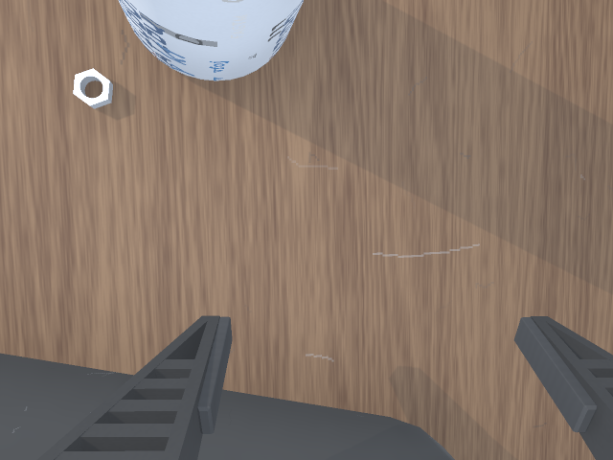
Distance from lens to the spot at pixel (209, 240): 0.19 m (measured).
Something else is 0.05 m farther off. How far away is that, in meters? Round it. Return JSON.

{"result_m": 0.24}

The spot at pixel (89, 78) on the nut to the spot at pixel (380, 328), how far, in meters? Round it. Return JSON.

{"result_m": 0.17}

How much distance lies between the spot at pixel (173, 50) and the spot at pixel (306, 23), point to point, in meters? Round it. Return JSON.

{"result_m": 0.07}

